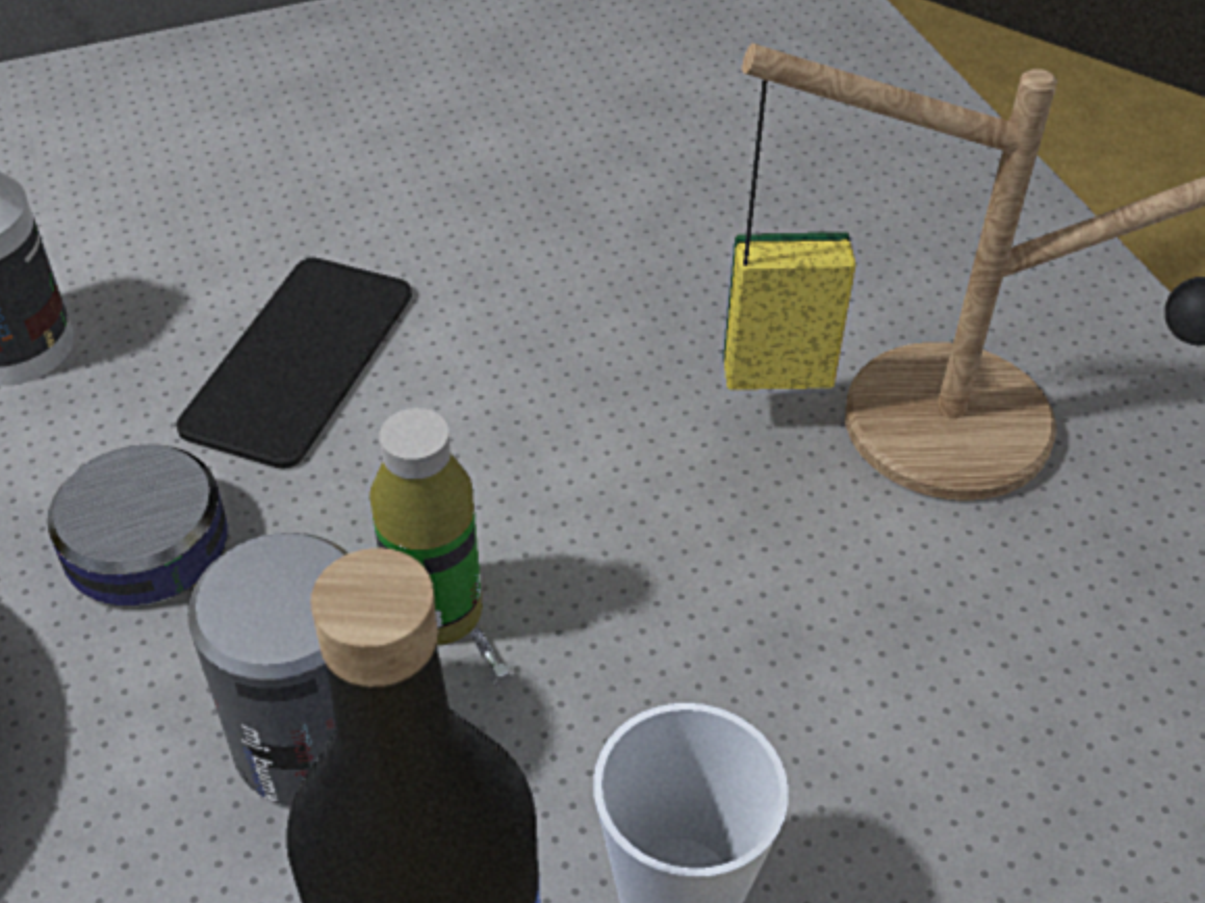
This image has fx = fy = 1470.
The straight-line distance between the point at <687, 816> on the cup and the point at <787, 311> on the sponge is 25.8 centimeters.
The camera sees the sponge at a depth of 73.7 centimeters.
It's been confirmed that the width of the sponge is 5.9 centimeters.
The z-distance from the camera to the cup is 62.7 centimeters.
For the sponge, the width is 5.9 centimeters.
